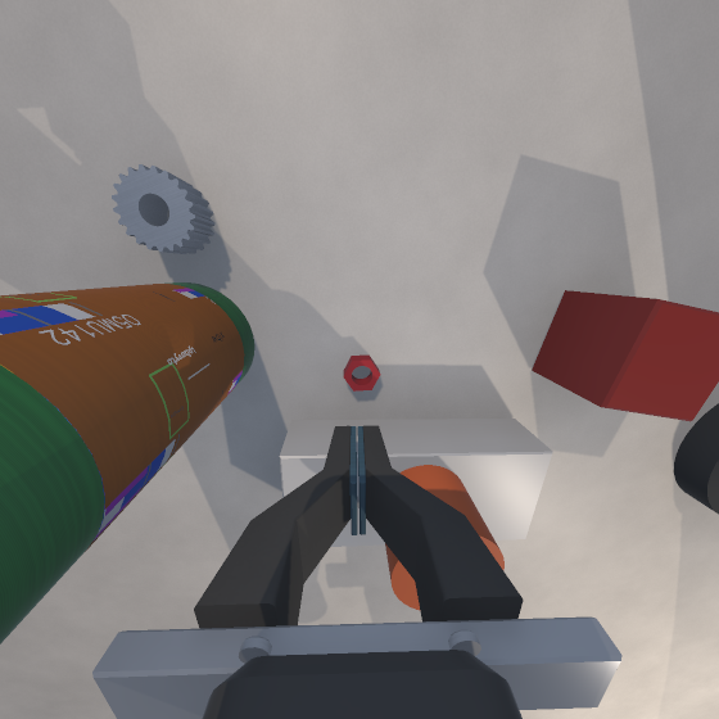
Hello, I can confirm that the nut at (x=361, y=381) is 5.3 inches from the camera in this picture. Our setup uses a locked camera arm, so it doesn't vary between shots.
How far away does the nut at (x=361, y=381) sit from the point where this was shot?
5.3 inches

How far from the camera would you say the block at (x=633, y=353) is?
About 3.8 inches

